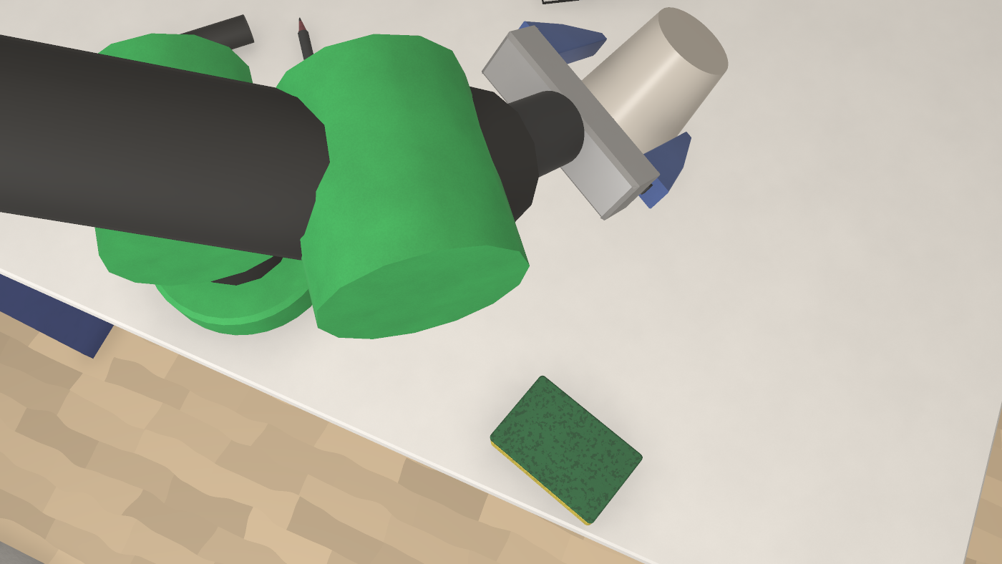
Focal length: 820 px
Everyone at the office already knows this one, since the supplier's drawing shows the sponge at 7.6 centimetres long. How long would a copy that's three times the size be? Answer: 22.8 centimetres
